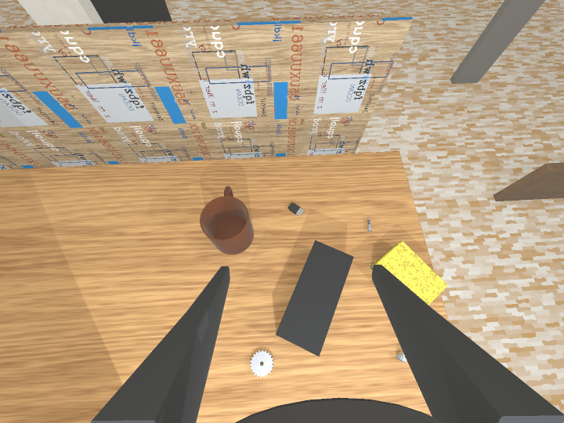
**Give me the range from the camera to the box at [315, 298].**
39.1 centimetres

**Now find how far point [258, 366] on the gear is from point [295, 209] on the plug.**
28 centimetres

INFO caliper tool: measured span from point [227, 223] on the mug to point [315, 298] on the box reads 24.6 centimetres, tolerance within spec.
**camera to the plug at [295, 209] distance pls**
56.7 centimetres

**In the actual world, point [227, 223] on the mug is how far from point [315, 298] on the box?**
24.6 centimetres

